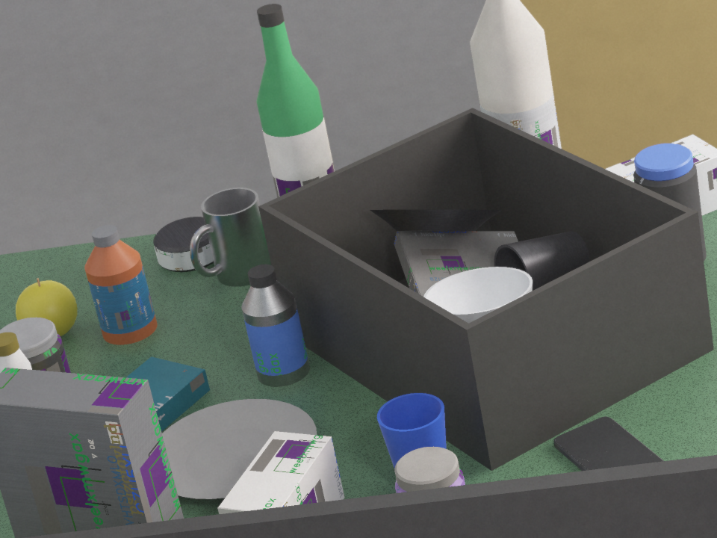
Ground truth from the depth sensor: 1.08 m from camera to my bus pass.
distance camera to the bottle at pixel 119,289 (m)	2.63
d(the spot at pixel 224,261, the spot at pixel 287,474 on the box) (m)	0.55
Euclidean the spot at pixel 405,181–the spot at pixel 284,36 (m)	0.23
